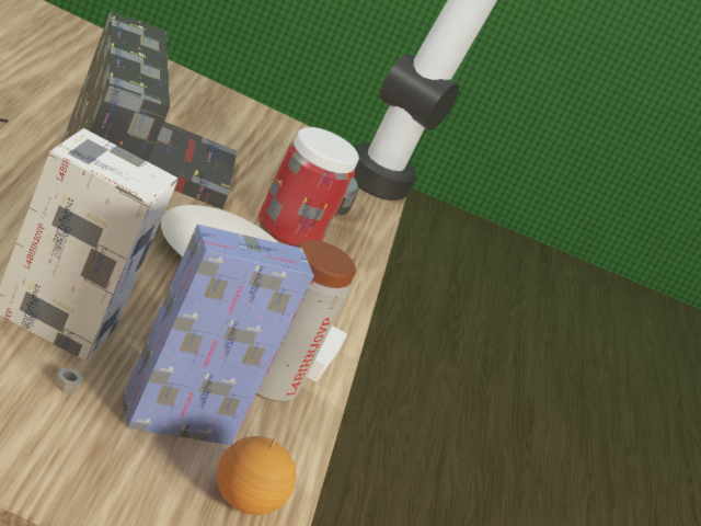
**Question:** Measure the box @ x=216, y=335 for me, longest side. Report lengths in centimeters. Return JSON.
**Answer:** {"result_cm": 18.5}

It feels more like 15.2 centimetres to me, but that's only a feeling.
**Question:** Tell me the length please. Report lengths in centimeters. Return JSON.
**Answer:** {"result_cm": 18.5}

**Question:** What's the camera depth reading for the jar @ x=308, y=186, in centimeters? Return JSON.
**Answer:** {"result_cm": 153.1}

